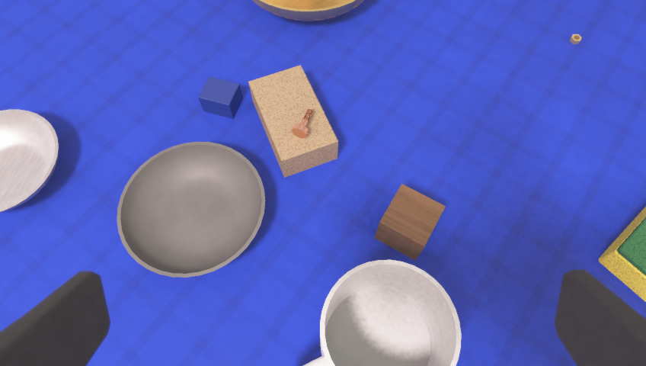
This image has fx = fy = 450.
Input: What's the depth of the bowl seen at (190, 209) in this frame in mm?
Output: 396mm
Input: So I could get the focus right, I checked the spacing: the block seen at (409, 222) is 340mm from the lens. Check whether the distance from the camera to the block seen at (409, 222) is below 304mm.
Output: nope
